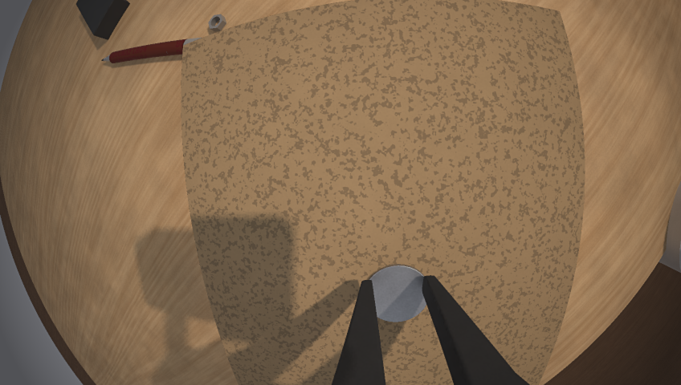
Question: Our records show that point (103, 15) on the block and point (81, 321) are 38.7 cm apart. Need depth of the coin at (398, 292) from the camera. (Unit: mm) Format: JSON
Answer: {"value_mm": 97}

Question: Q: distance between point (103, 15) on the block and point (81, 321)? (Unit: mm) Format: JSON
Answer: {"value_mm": 387}

